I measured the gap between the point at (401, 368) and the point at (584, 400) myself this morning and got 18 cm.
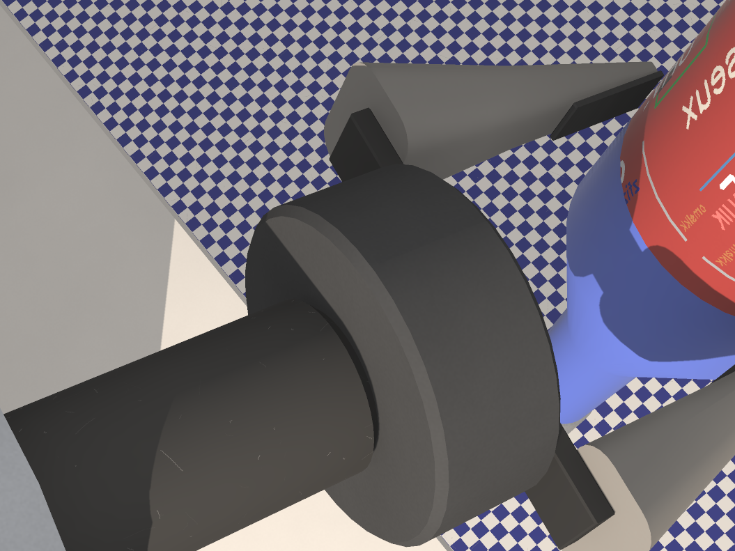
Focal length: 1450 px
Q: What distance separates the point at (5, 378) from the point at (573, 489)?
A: 33.9 cm.
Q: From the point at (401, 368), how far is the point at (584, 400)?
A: 18 cm.
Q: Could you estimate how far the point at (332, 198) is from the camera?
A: 30.1 cm.
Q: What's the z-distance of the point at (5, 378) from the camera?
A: 58.6 cm.
